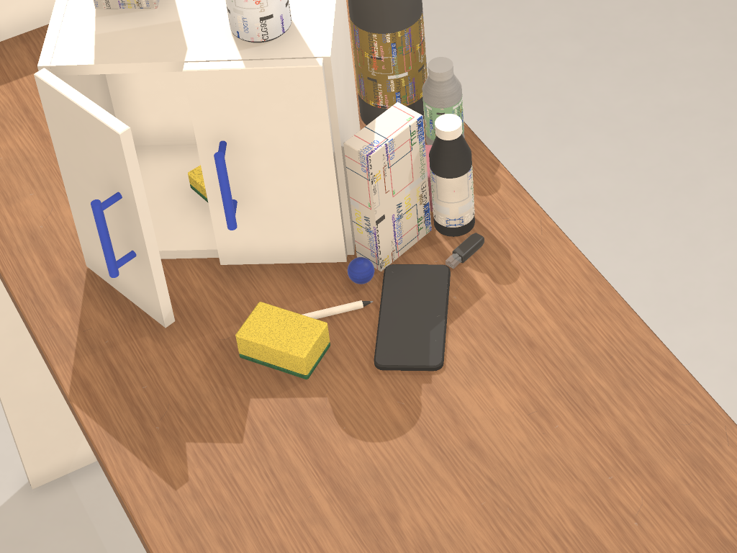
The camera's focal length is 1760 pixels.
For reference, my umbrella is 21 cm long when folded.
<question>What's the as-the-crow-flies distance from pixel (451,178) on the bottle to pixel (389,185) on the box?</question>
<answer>about 8 cm</answer>
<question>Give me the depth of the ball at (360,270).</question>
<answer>about 198 cm</answer>
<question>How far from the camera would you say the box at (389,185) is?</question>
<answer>about 195 cm</answer>
